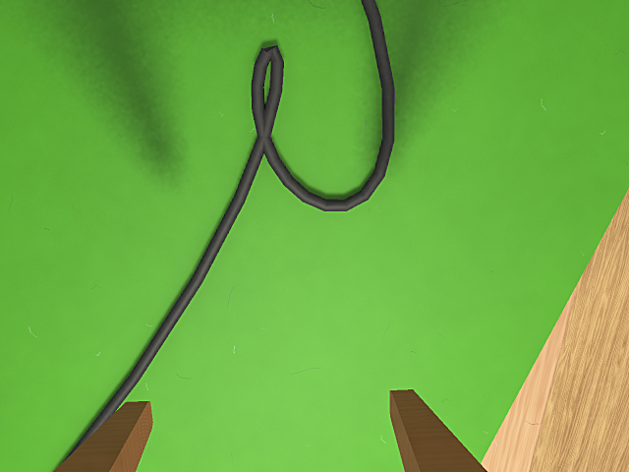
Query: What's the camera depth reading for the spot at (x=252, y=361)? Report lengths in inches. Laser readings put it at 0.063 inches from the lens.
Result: That 0.063 inches doesn't fit this picture. I'd estimate 9.4 inches.
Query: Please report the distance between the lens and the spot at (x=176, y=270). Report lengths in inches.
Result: Roughly 8.9 inches
